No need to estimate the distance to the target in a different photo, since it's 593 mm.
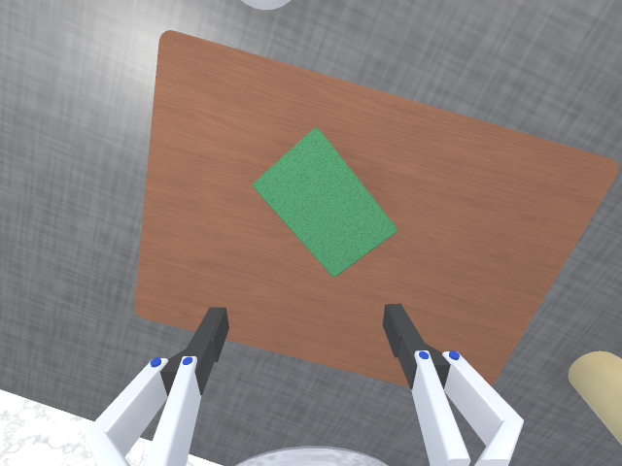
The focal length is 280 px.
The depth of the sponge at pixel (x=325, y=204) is 225 mm.
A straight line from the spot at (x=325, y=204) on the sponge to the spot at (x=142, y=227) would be 192 mm long.
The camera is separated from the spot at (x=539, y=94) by 230 mm.
